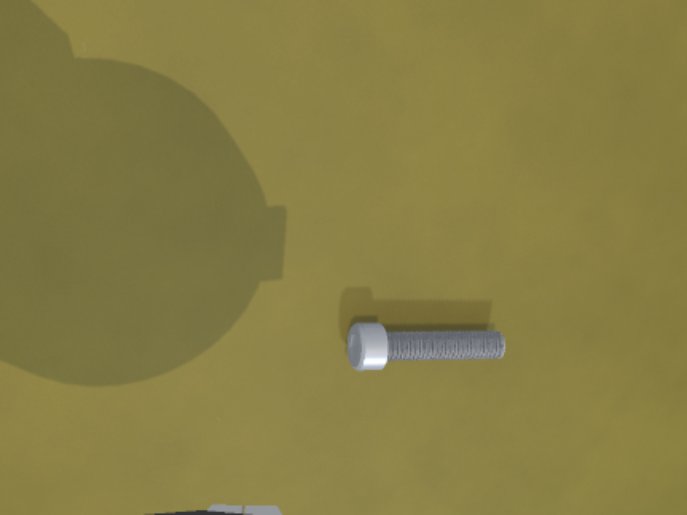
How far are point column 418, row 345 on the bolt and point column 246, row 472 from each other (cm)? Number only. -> 9.4
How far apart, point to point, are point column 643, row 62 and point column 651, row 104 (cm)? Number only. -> 1.8
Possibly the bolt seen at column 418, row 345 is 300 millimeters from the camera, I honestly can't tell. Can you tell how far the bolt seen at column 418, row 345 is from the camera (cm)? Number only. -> 28.3
